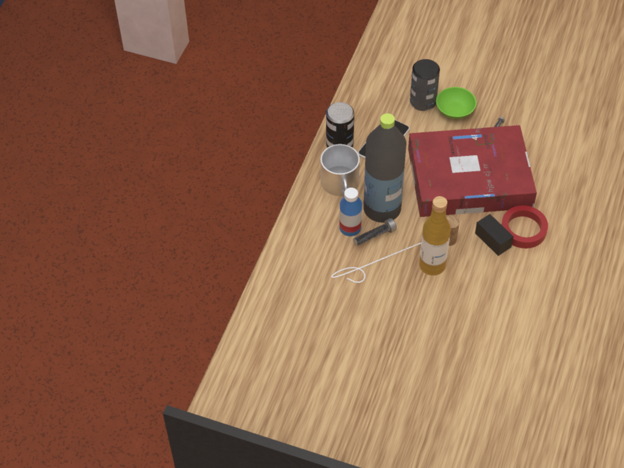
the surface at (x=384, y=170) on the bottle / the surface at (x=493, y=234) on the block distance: 0.3 metres
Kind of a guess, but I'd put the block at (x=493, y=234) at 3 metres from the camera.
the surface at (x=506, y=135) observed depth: 2.9 metres
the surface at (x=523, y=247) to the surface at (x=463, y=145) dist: 0.3 metres
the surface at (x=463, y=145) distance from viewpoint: 2.9 metres
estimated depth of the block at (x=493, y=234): 2.8 metres
